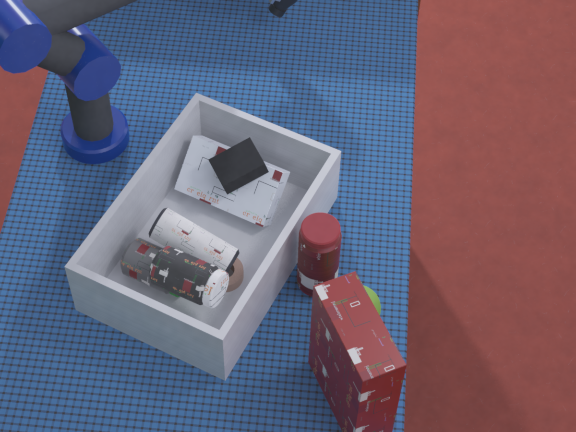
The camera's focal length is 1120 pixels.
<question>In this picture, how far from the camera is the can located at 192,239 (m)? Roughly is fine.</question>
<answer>1.7</answer>
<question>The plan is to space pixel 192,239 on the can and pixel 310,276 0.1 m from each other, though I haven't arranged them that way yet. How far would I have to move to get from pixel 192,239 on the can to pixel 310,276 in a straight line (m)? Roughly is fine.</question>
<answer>0.2</answer>
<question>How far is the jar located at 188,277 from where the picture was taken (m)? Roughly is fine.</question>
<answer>1.6</answer>
